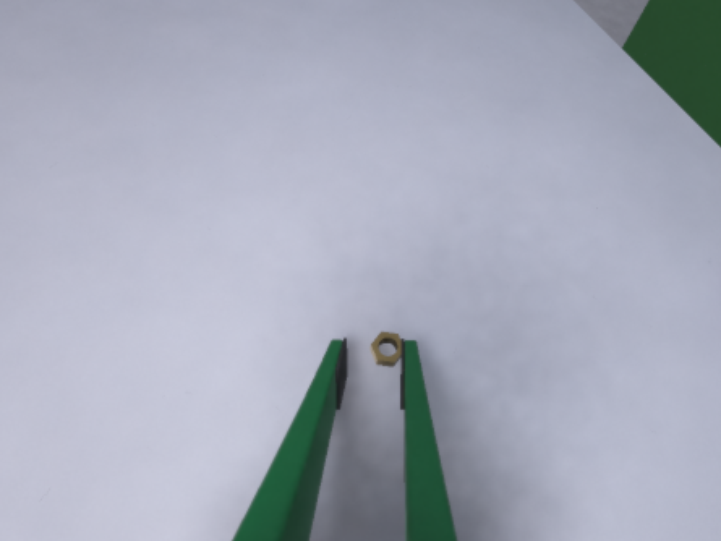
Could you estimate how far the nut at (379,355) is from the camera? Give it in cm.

19.1

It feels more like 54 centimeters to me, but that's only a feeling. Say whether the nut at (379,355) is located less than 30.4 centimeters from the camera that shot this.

yes

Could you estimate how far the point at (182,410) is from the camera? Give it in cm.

18.6

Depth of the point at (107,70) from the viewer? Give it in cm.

28.5

